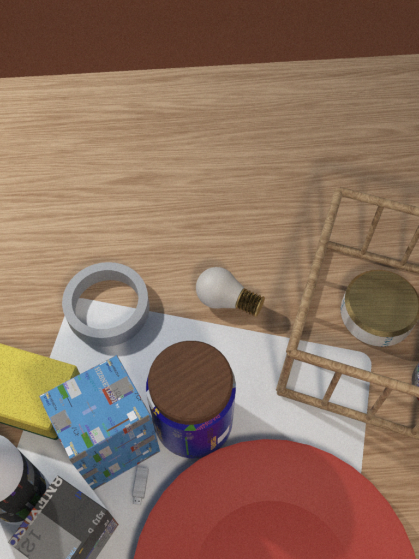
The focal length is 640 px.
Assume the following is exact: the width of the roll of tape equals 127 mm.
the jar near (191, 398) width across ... 106 mm
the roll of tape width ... 127 mm
